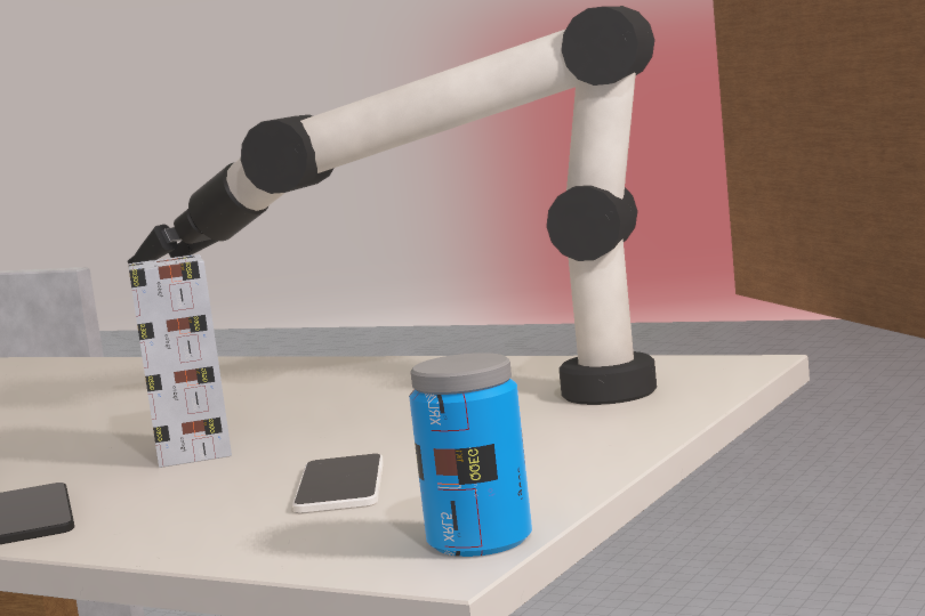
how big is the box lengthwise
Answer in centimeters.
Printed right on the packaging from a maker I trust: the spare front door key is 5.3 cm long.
19.6 cm
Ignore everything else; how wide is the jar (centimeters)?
7.5 cm
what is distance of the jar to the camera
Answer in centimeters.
106 cm
